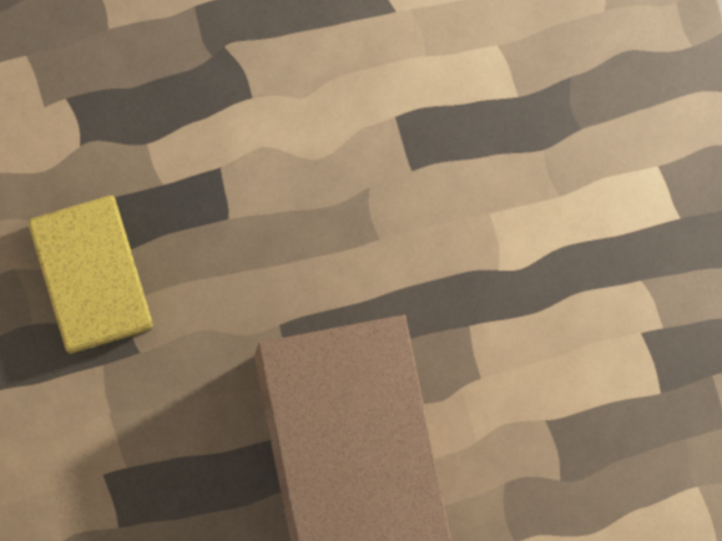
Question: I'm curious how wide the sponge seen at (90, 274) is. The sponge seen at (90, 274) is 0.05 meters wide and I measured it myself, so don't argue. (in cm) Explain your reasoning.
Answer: Physical size ≈ 5.0 cm, as given
Answer: 5.0 cm
